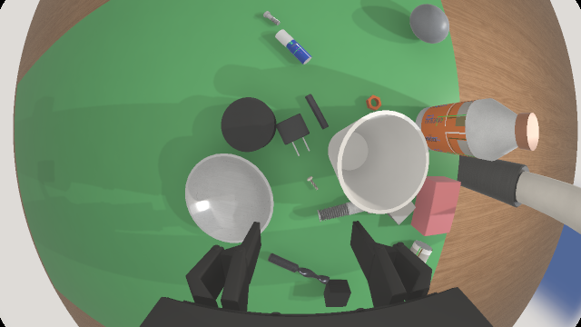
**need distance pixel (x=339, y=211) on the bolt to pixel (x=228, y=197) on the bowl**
Roughly 137 millimeters in a straight line.

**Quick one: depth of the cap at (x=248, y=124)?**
211 millimeters or so.

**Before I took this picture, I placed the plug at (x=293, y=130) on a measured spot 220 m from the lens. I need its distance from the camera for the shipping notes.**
I think there's been a mix-up: it looks like 219 millimeters, not 220 m.

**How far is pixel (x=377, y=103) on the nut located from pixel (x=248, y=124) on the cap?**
Approximately 154 millimeters.

